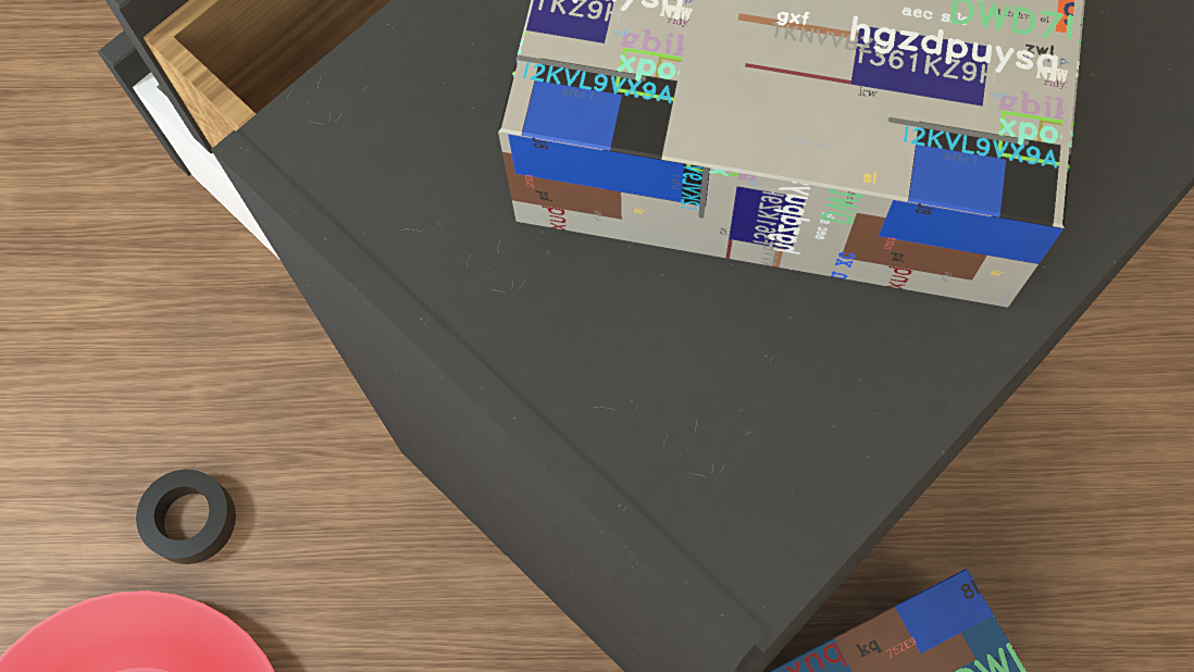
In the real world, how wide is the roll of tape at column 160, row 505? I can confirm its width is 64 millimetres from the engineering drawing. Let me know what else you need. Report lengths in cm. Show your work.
Physical size ≈ 6.4 cm (your figure)
No estimate is needed, so the answer is 6.4 cm.
